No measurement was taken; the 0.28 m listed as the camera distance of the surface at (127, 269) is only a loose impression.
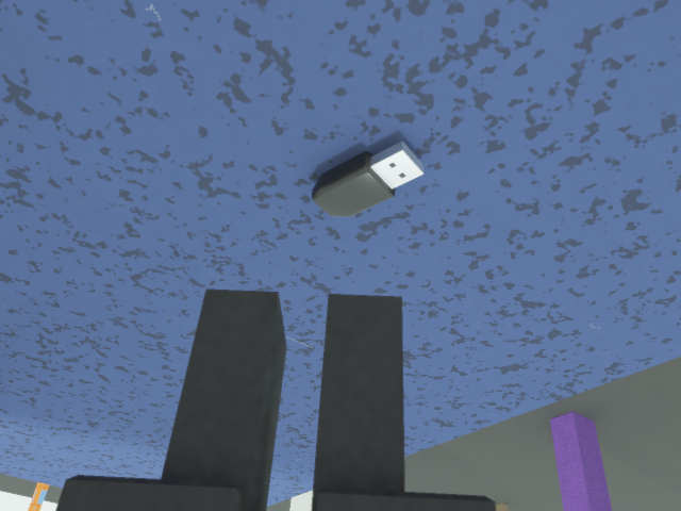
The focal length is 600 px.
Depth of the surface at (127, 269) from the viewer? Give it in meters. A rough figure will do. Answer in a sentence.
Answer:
Seen from the camera, the surface at (127, 269) lies at a depth of 0.25 m.
